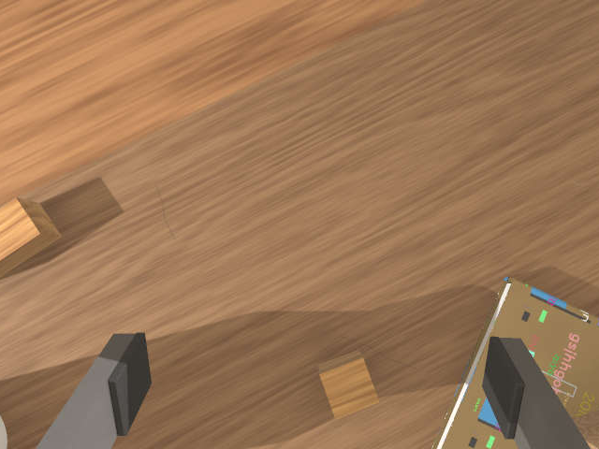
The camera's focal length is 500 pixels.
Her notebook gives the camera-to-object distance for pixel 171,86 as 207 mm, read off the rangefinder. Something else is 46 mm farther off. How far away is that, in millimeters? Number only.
253
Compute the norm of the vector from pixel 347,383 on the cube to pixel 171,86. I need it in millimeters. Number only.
135
